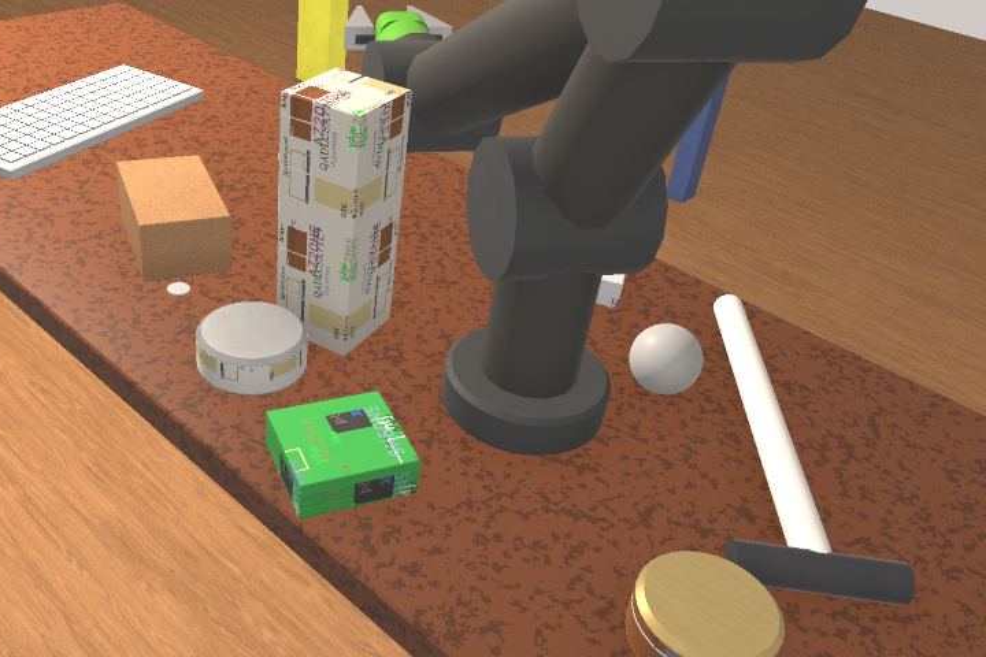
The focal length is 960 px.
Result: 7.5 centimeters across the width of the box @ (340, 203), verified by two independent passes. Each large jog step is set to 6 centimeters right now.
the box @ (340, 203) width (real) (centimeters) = 7.5
